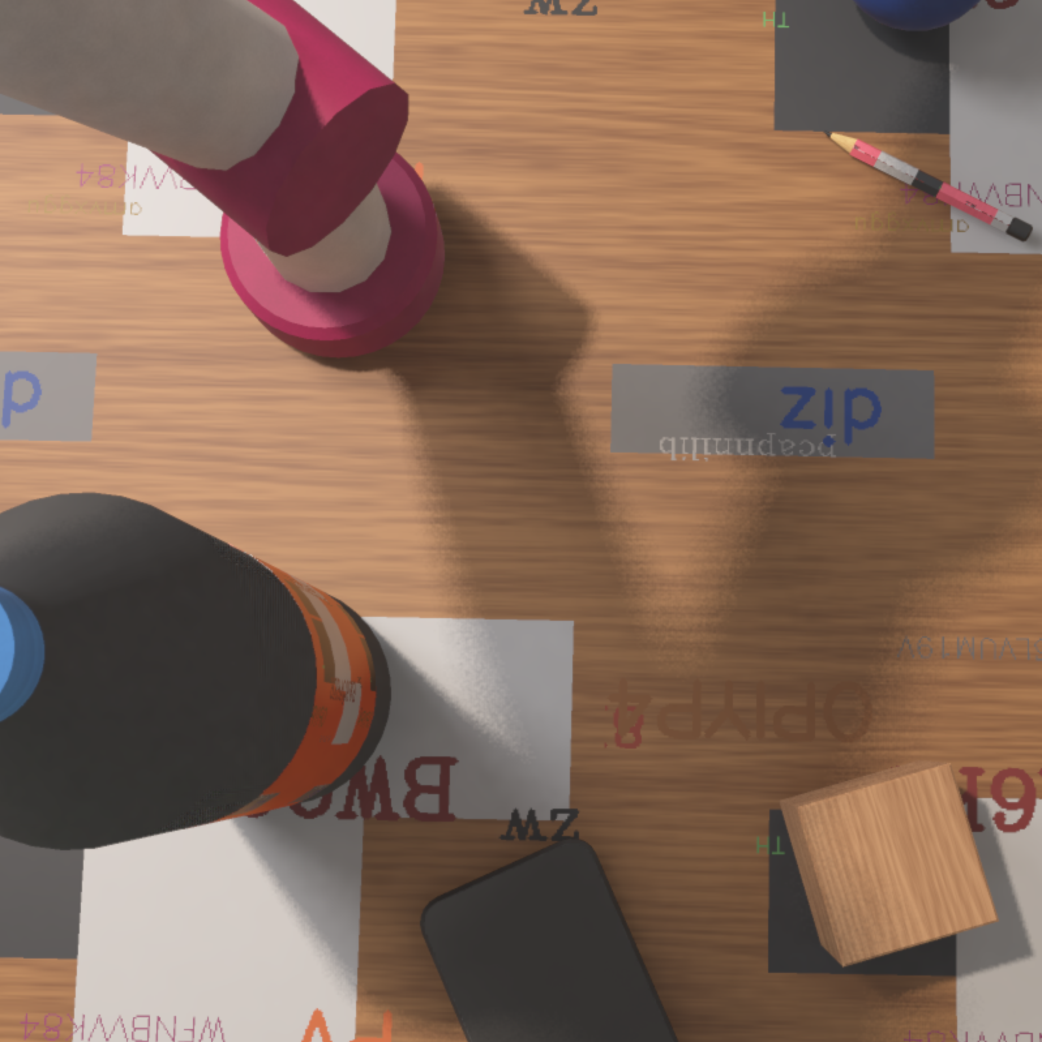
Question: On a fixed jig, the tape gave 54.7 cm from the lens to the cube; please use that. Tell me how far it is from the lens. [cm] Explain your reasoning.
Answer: Depth = 54.7 cm (as stated)
So the depth is 54.7 cm.
